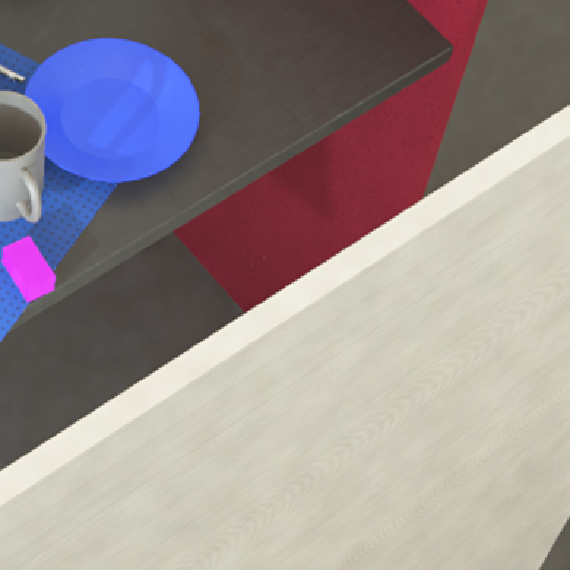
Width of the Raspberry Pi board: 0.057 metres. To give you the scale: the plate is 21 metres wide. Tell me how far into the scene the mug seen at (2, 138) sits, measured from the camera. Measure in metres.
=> 2.14 metres
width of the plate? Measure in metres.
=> 21 metres can't be right. It looks like about 0.17 metres.
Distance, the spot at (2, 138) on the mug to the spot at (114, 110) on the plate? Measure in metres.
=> 0.13 metres
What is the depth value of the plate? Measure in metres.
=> 2.2 metres
